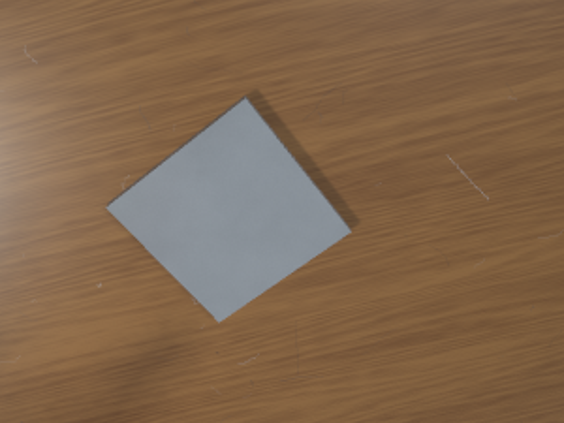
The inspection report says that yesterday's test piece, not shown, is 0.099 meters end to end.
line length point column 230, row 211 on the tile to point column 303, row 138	0.04 meters
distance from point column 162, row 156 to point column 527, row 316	0.19 meters
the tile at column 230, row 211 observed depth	0.27 meters
